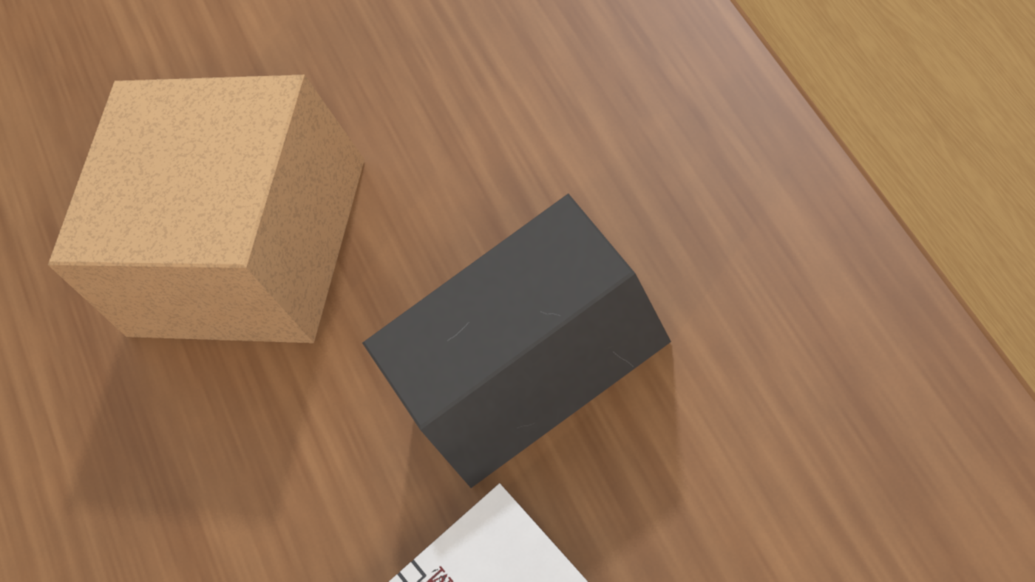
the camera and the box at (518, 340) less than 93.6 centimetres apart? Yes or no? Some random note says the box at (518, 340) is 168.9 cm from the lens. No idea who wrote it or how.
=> yes
